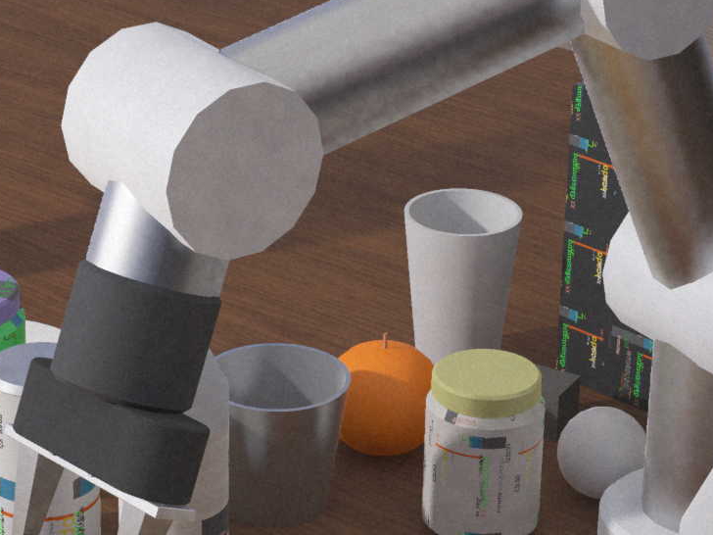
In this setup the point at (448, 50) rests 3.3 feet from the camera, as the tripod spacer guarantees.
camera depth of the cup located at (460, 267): 4.4 feet
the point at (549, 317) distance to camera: 4.7 feet
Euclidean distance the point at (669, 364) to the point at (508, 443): 0.3 feet
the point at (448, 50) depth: 3.3 feet
